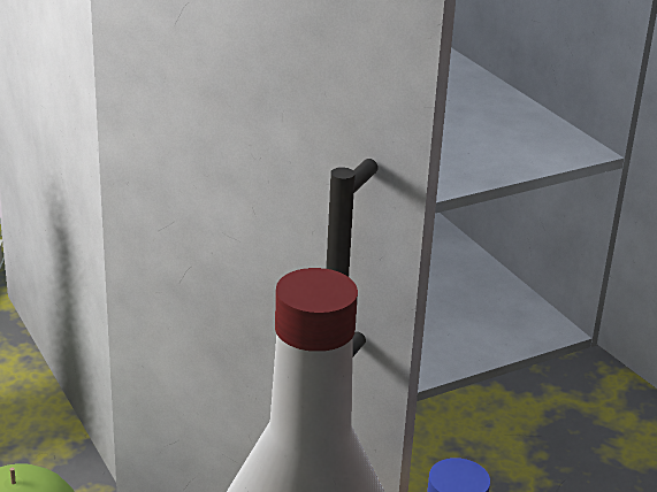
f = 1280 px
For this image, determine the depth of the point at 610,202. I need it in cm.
About 90.9 cm
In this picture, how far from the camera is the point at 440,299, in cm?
About 100.1 cm
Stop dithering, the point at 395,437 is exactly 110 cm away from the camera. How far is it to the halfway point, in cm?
55 cm
